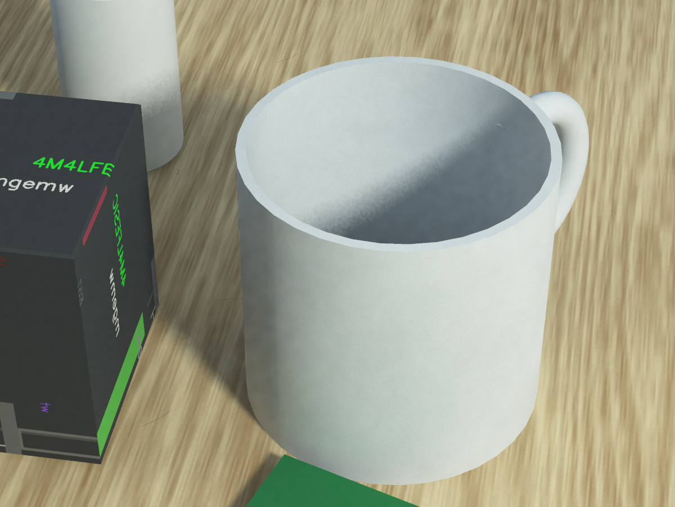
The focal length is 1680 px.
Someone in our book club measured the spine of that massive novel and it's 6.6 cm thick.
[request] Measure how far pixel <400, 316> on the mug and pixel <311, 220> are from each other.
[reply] 8.8 cm
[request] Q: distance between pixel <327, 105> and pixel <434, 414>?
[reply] 9.9 cm
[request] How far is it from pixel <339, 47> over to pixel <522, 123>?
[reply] 19.1 cm
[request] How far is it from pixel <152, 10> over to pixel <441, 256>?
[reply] 17.6 cm
